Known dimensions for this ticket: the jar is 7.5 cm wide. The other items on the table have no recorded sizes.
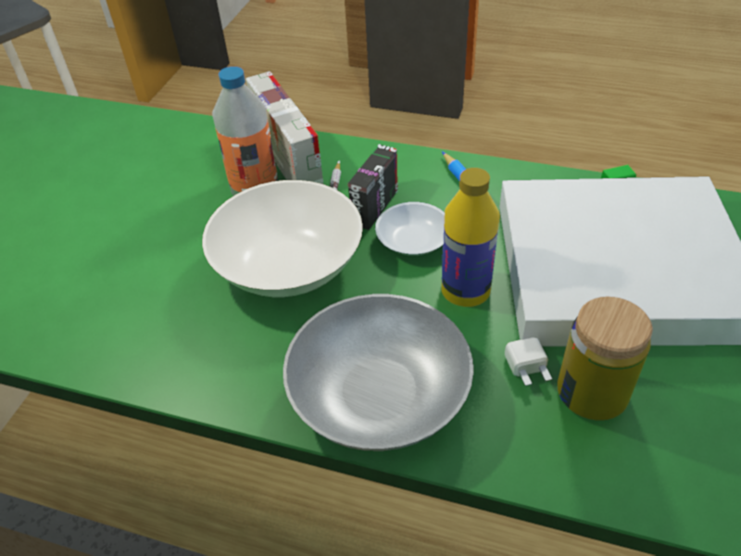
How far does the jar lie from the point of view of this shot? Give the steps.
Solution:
Real size ≈ 7.5 cm (as stated)
Opposite edges: (566, 348), (641, 367)
Size in pixels = √((641 − 566)² + (367 − 348)²) = 77 px
Focal length ≈ 710 px
Distance from the camera = focal length × real size ÷ size in pixels = 710 × 7.5 ÷ 77 = 69.2 cm
